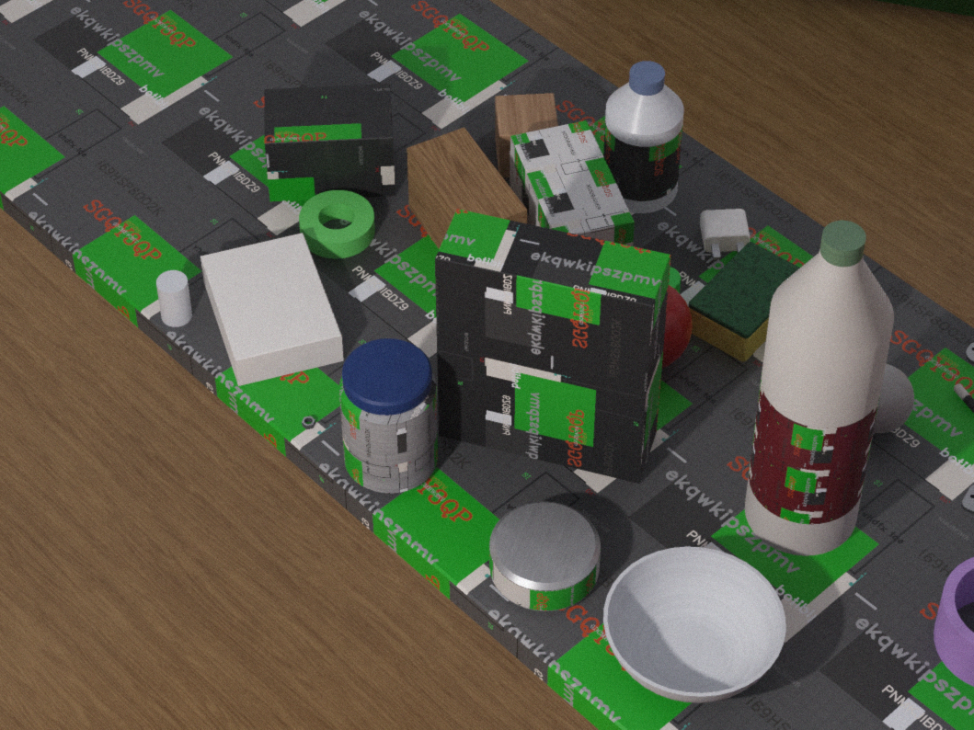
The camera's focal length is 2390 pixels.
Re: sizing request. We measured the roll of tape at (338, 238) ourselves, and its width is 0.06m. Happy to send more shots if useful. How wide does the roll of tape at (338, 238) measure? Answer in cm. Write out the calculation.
Actual size ≈ 6.0 cm (your figure)
Answer: 6.0 cm
